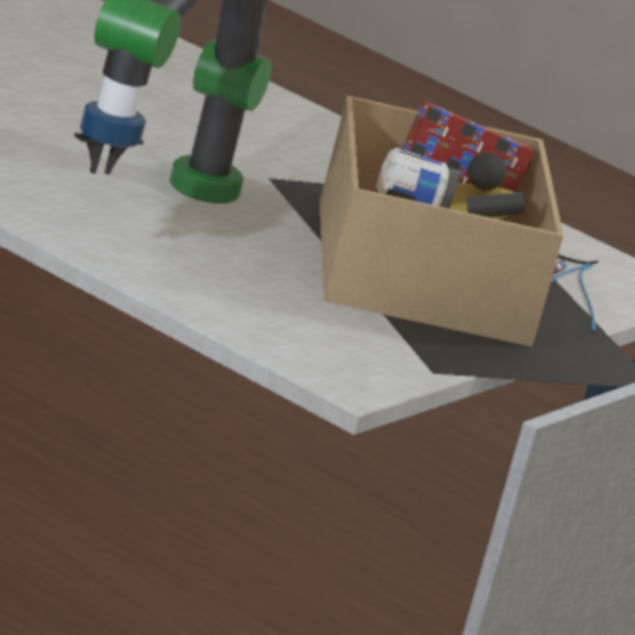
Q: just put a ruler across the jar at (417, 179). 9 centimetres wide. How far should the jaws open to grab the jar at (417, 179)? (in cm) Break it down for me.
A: Real size = 9.0 cm (as stated)
Answer: 9.0 cm
